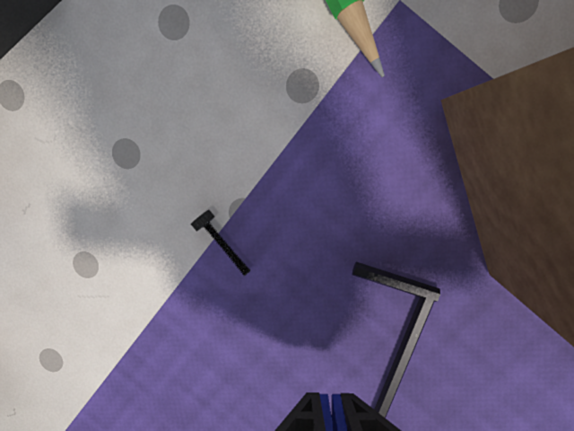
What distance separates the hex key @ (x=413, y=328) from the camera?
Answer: I'd estimate 11.1 centimeters.
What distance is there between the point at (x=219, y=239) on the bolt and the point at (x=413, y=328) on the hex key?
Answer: About 6.5 centimeters, straight-line.
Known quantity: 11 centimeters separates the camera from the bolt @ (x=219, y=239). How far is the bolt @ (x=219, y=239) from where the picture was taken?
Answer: 11 centimeters from the camera.
